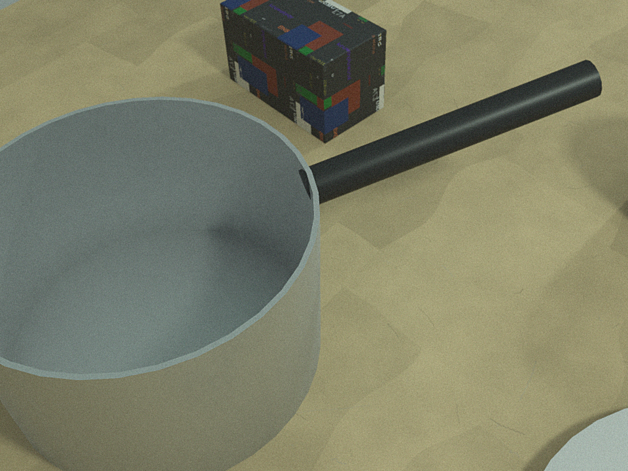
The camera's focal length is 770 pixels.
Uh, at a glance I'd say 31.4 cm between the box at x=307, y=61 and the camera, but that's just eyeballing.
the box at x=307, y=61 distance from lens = 56.7 cm.
